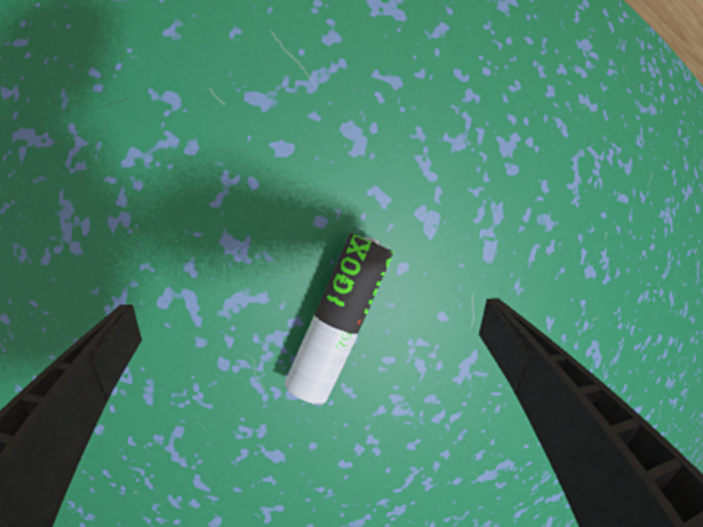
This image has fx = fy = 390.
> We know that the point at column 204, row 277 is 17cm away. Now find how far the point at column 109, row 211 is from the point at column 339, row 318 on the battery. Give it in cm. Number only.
11.7
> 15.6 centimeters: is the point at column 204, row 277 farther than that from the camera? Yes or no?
yes
